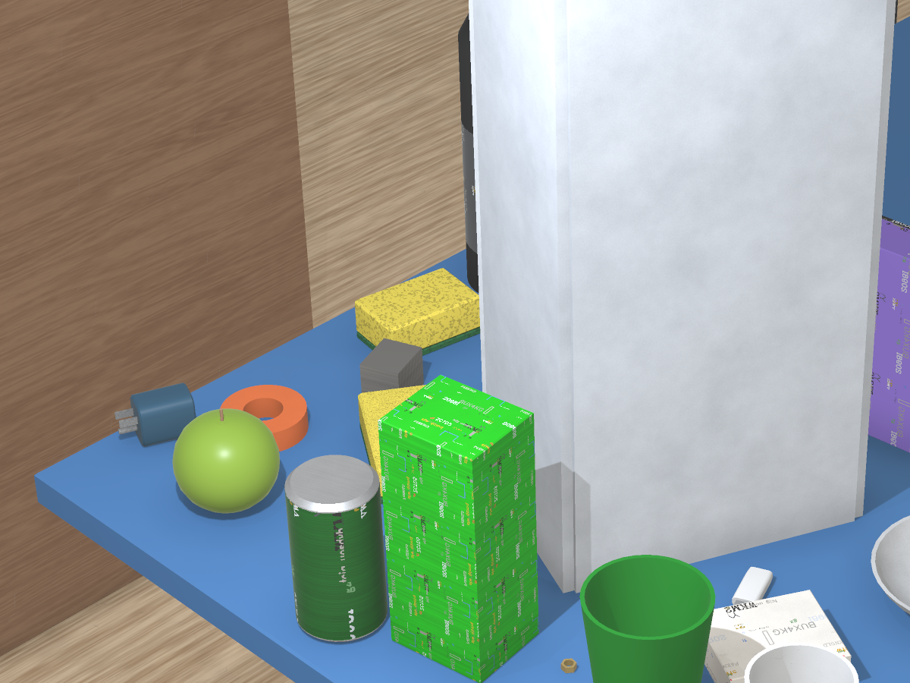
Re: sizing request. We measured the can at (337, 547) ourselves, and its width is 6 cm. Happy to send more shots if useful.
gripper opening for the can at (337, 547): 6 cm
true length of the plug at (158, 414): 6 cm
